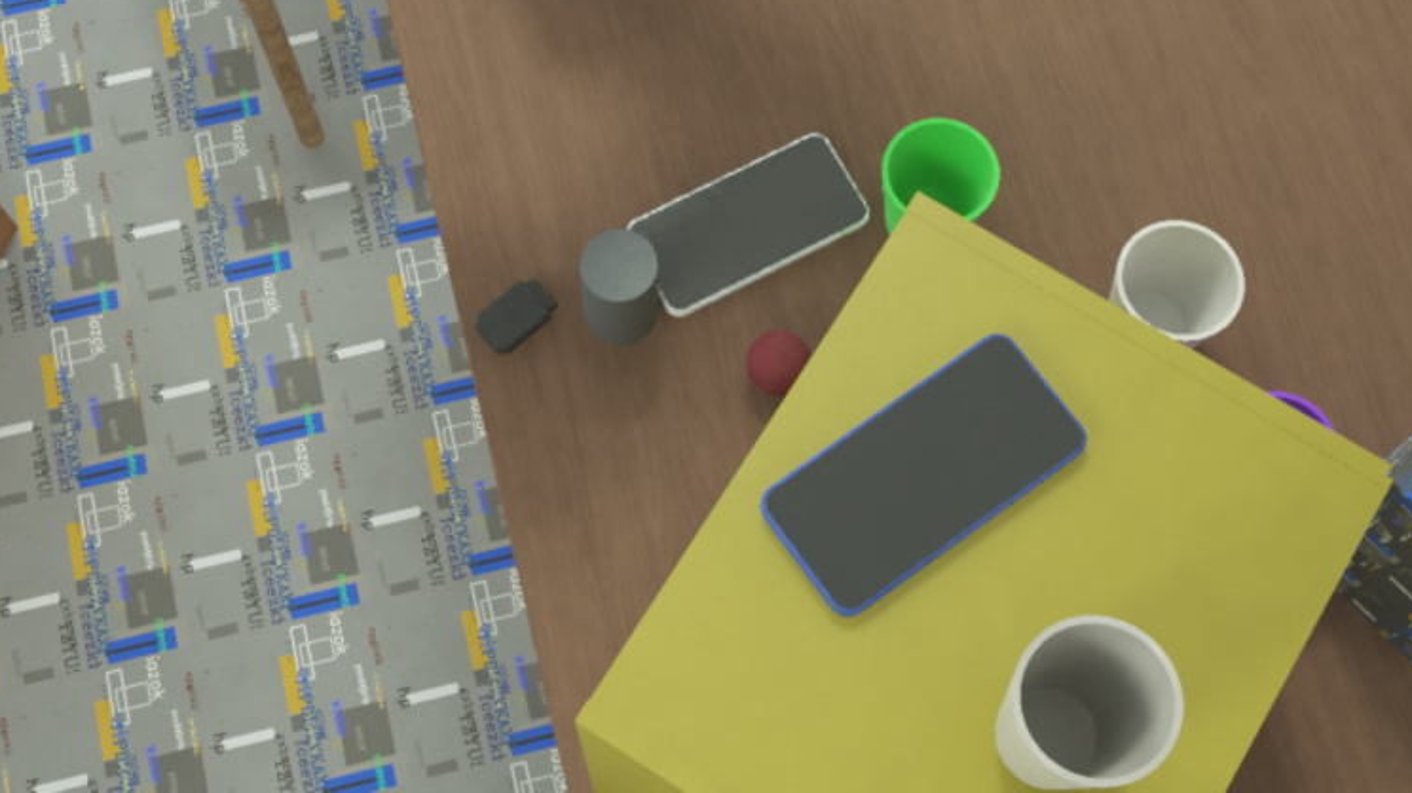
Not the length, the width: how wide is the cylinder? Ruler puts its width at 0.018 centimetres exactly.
About 4.2 centimetres, going by the photo. Is 0.018 centimetres a typo?
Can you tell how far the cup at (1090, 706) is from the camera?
Approximately 86.4 centimetres
